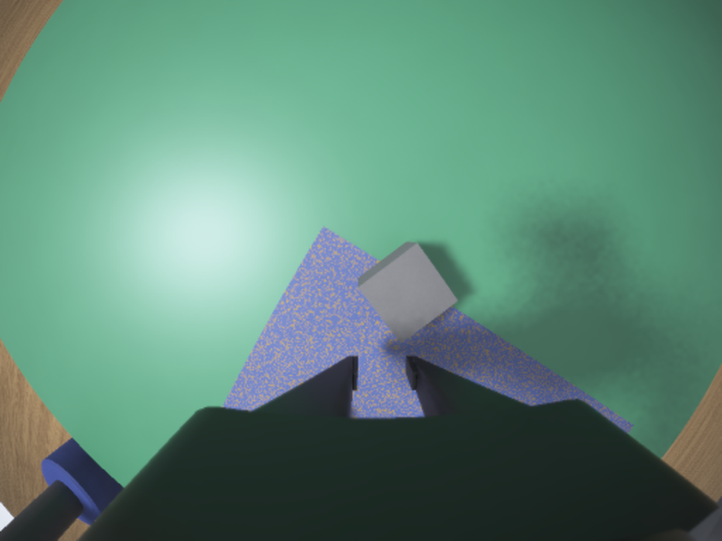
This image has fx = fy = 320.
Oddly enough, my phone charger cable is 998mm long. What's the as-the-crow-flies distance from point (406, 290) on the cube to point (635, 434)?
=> 258mm
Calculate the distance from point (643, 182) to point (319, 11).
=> 237mm
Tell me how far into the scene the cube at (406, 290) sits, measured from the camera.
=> 130mm
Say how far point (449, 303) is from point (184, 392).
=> 164mm
